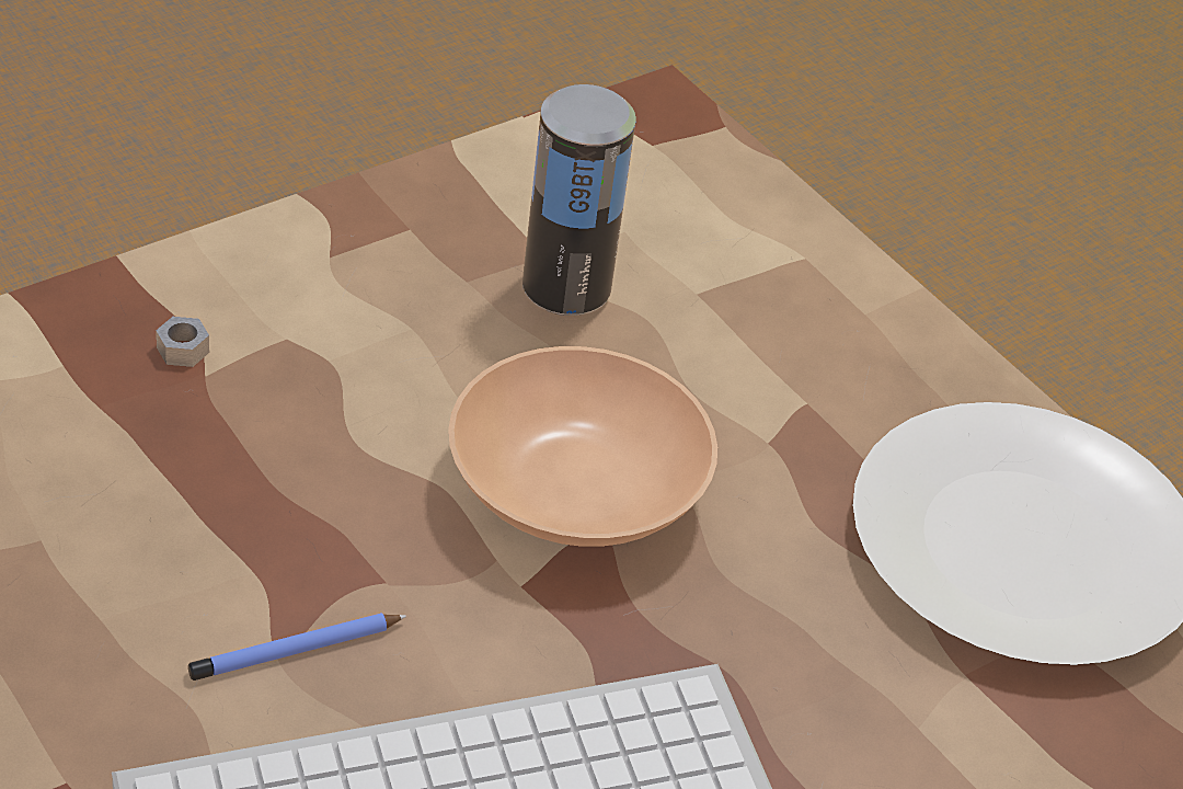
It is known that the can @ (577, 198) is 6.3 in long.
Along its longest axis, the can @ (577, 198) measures 6.3 in.
